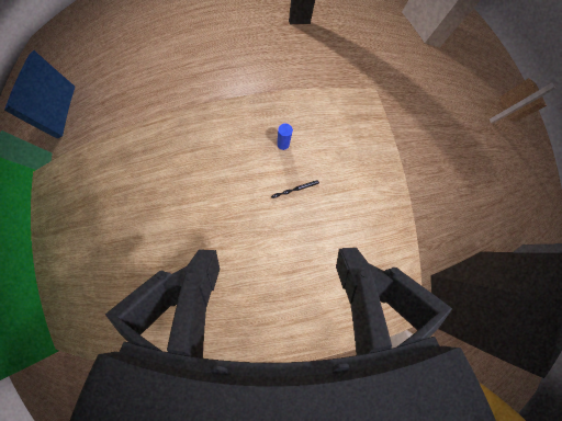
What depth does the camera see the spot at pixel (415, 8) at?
roughly 45.6in

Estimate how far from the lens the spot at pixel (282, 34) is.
roughly 47.3in

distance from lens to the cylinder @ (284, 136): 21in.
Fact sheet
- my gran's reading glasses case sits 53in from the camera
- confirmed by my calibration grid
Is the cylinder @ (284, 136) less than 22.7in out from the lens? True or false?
true

